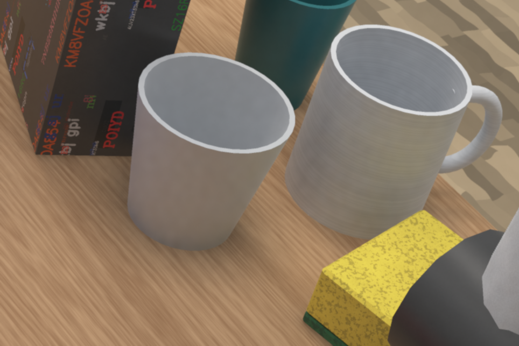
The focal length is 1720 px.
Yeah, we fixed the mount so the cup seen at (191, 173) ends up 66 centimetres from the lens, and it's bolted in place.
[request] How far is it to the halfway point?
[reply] That would be 33 centimetres.
